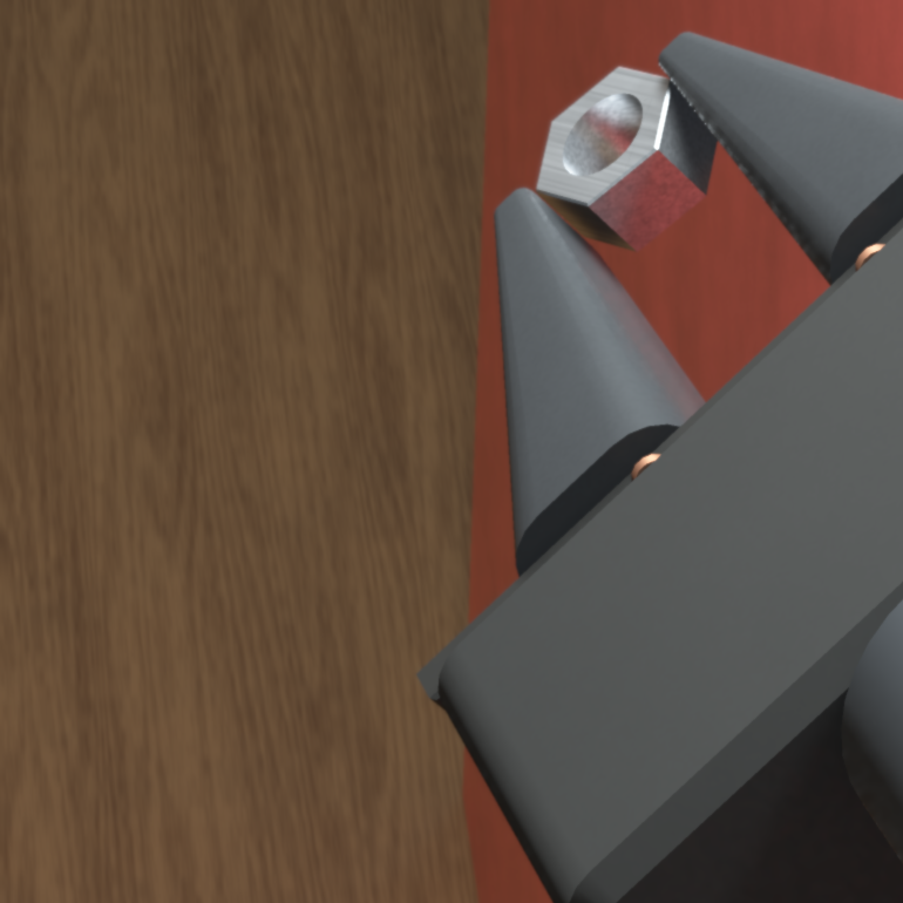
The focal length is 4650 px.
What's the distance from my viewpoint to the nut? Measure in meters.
0.566m
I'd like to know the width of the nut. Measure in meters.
0.021m
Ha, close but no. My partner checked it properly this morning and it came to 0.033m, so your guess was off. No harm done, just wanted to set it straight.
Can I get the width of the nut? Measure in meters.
0.033m
